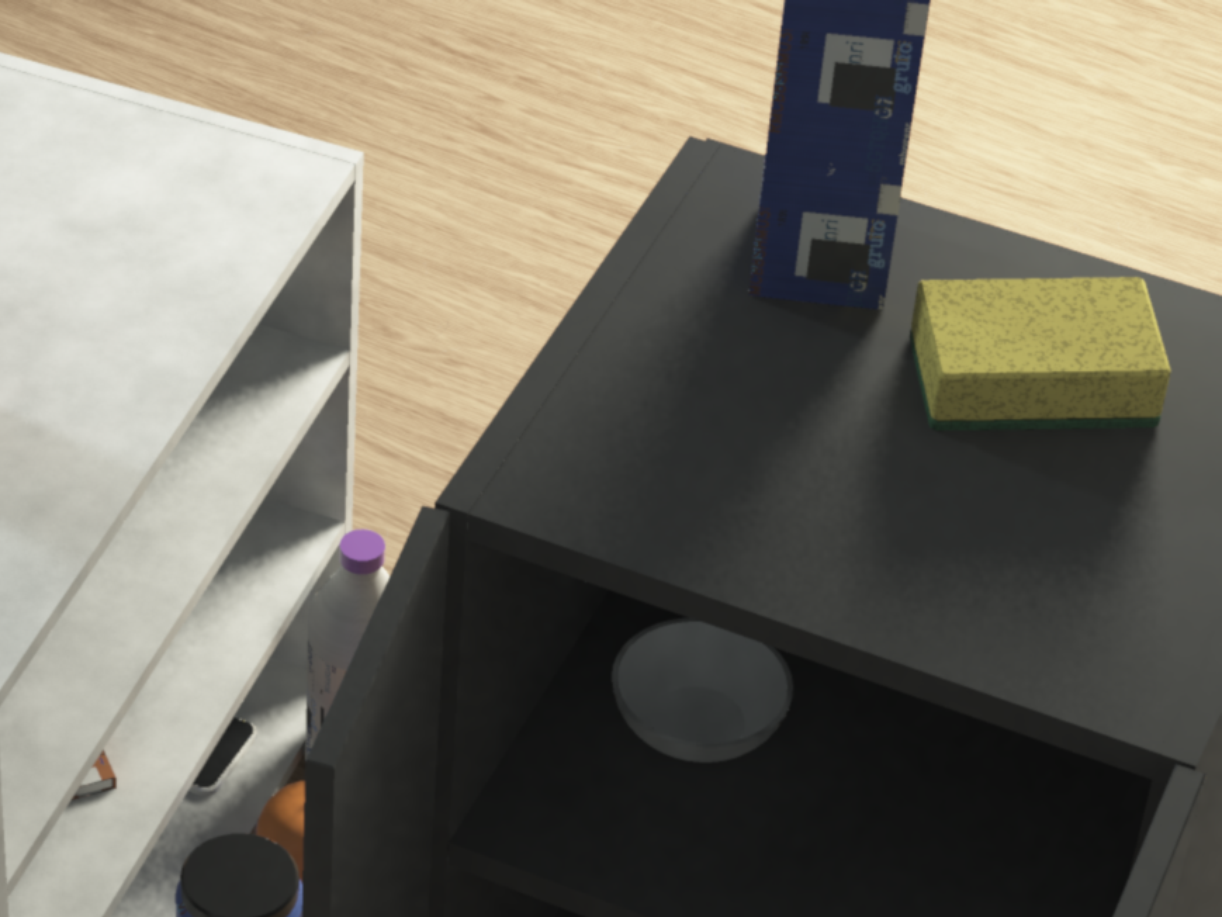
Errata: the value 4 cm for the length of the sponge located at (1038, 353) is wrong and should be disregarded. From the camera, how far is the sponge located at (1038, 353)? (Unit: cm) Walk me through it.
Physical size ~ 12.0 cm
Edges: (914, 355), (1165, 351)
Size in pixels = sqrt((1165 - 914)**2 + (355 - 351)**2) = 251 px
Focal length ~ 3940 px
Depth = focal length * physical size / size in pixels = 3940 * 12.0 / 251 = 188.4 cm
